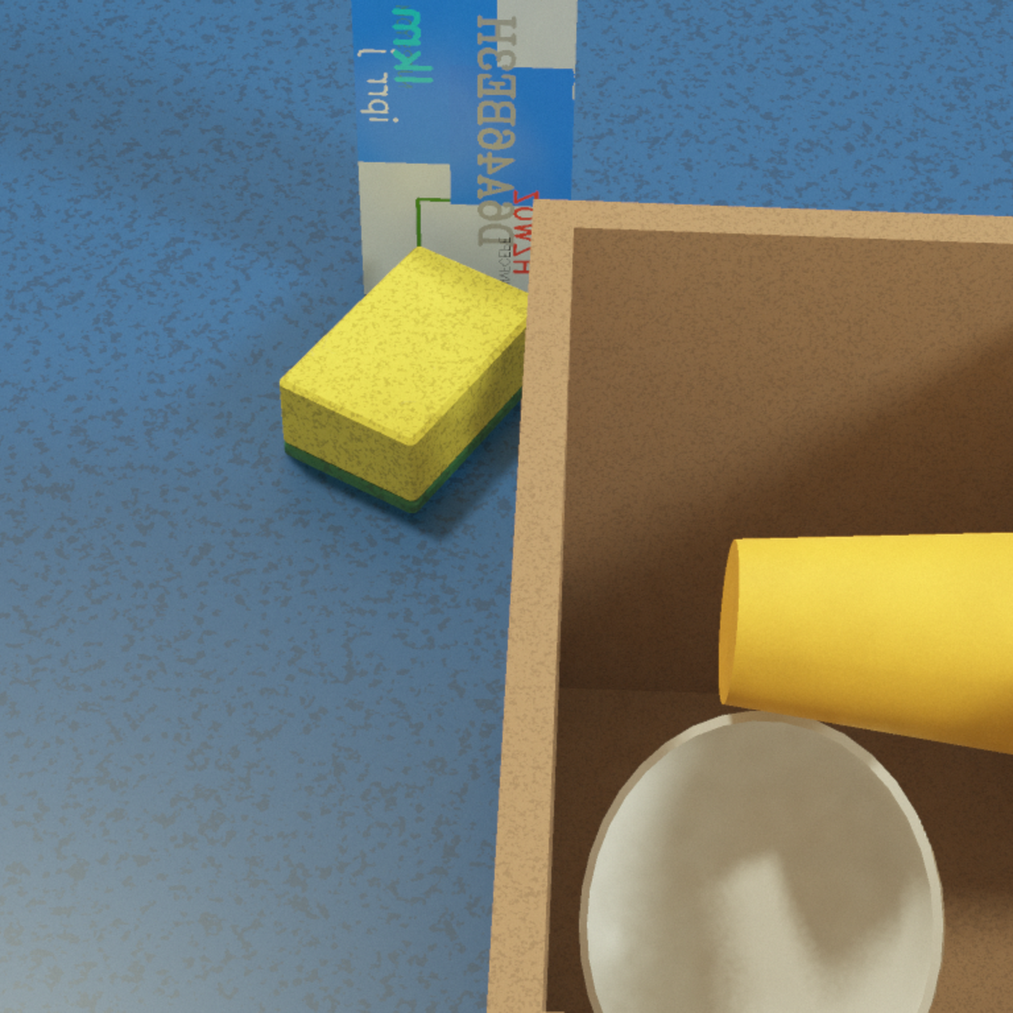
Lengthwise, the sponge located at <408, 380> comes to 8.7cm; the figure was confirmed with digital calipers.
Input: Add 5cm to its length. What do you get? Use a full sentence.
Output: Going by the figure you gave, it's 13.7cm.
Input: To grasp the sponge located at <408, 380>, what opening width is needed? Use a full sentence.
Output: The width across the sponge located at <408, 380> works out to 6cm.
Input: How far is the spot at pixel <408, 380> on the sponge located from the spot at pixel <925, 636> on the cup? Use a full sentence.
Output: The segment joining the spot at pixel <408, 380> on the sponge and the spot at pixel <925, 636> on the cup has a length of 27.9cm.
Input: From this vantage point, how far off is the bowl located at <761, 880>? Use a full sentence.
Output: The range from the camera to the bowl located at <761, 880> is 65.8cm.
